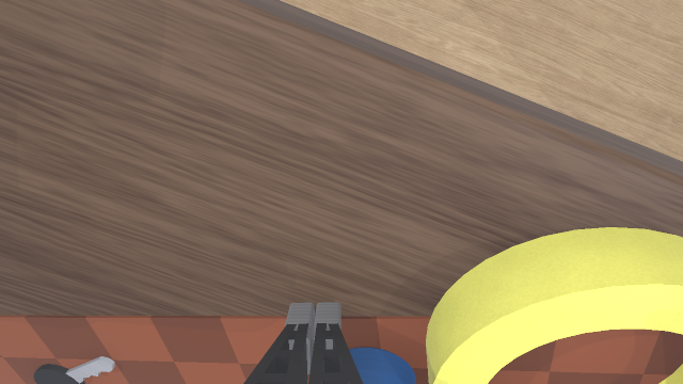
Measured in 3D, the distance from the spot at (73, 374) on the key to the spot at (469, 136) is 8.6 inches.
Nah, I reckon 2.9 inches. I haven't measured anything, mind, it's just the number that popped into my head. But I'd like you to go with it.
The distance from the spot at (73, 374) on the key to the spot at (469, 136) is 8.6 inches.
